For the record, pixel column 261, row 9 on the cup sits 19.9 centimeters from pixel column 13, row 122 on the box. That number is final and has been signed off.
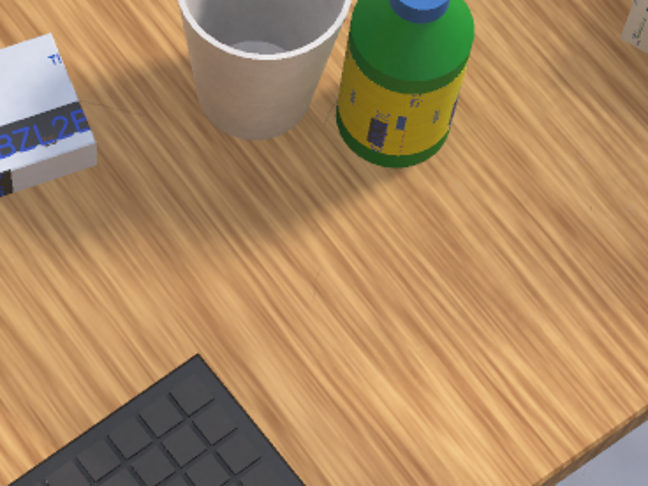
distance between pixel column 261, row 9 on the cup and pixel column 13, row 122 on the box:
19.9 centimeters.
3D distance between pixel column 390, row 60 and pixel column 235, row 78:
10.6 centimeters.
